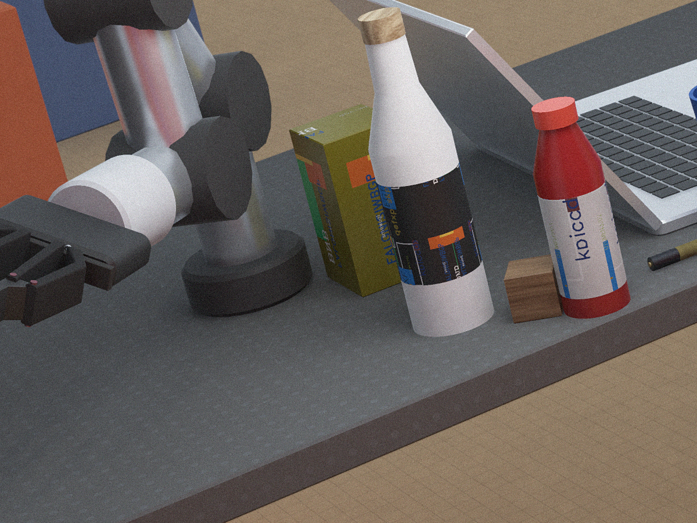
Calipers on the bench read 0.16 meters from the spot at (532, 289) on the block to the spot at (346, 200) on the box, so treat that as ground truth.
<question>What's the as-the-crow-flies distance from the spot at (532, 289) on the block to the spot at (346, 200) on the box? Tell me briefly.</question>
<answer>0.16 meters, going by the figure you gave.</answer>
